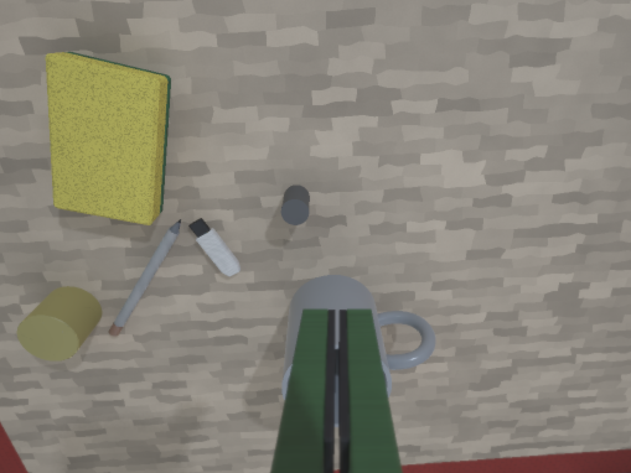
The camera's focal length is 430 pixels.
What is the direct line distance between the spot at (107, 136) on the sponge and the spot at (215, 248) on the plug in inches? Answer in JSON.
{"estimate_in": 3.9}
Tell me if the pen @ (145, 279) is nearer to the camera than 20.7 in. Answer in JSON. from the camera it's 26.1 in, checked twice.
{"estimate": false}
